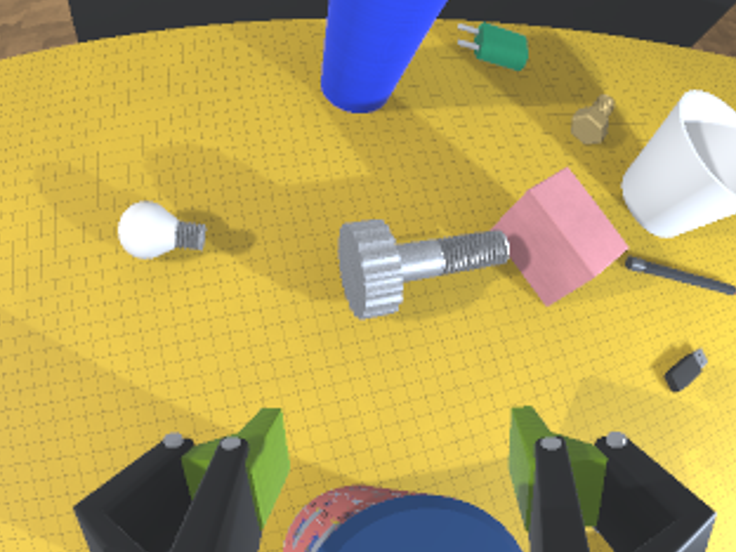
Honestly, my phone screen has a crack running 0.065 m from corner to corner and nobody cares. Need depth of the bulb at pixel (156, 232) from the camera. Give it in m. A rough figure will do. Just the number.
0.24
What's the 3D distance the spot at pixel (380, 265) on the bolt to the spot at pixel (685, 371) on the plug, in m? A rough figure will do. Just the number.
0.22
